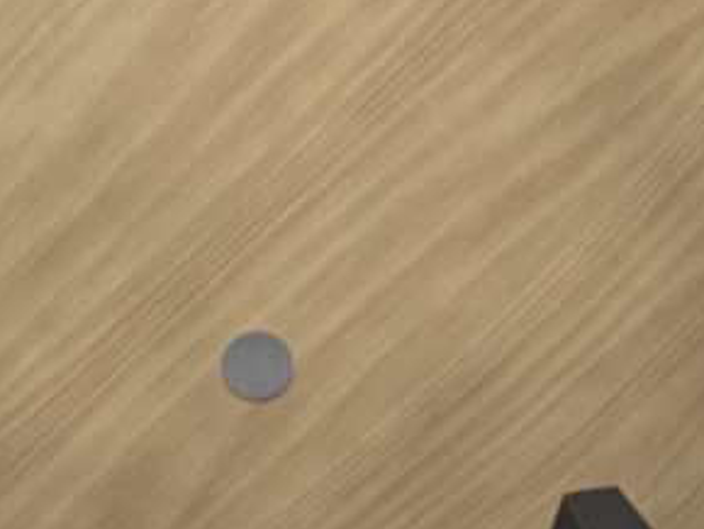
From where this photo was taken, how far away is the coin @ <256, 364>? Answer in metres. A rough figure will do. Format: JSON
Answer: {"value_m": 0.19}
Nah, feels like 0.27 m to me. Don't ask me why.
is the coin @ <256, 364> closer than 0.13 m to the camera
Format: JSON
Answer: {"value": false}
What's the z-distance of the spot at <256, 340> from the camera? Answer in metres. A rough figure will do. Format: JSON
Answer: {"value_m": 0.19}
